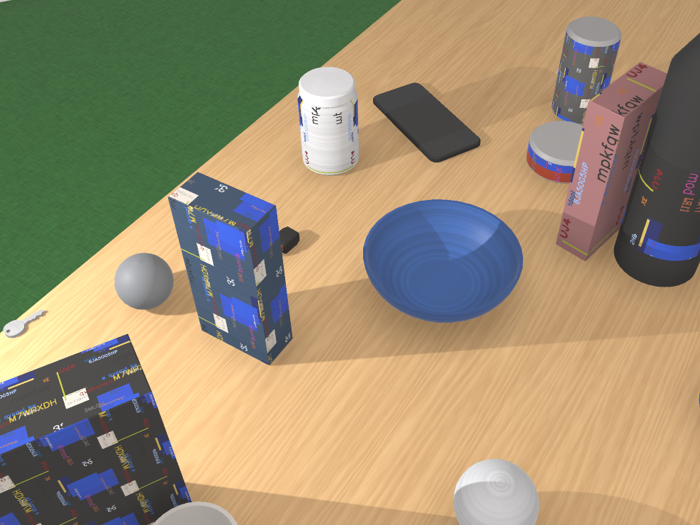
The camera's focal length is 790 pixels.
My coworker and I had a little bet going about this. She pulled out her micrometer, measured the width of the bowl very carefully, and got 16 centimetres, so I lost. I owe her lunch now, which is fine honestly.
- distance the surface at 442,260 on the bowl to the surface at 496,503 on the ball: 31 centimetres
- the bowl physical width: 16 centimetres
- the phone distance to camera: 101 centimetres
